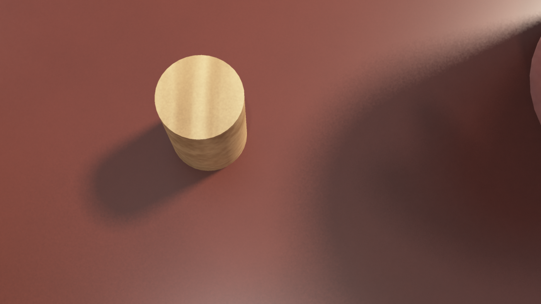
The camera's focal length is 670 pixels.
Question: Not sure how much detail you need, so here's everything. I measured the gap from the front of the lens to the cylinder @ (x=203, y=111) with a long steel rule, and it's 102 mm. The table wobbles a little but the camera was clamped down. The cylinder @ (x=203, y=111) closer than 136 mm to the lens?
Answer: Yes

